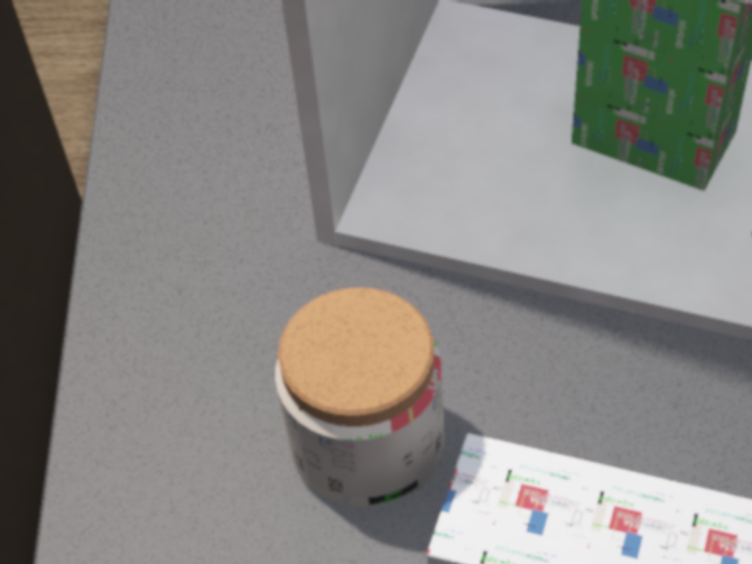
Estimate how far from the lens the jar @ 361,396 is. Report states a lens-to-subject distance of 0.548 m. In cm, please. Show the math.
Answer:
Distance from the camera = 54.8 cm (your figure)
No estimate is needed, so the answer is 54.8 cm.
